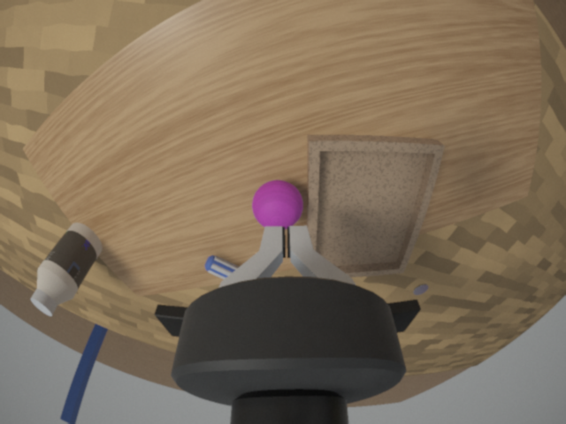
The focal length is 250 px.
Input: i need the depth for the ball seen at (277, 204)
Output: About 17.9 cm.
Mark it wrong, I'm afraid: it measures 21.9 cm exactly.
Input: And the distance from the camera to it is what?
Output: The depth is 21.9 cm.
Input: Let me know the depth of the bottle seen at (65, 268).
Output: Depth: 23.9 cm.
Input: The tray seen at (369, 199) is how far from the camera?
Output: 26.3 cm from the camera.
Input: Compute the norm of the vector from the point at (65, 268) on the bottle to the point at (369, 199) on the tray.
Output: Straight line: 38.5 cm.
